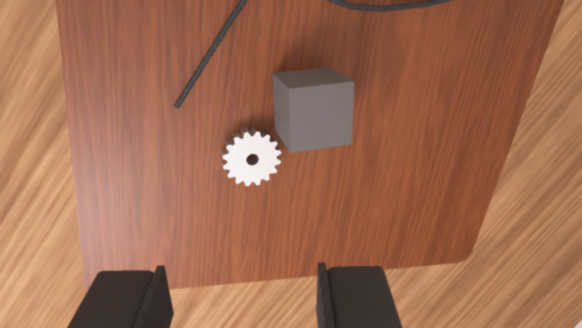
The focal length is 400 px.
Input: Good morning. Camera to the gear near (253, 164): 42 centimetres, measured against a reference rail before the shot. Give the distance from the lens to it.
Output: 42 centimetres
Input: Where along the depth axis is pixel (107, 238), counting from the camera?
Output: Approx. 43 centimetres
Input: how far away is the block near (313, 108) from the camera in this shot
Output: Approx. 36 centimetres
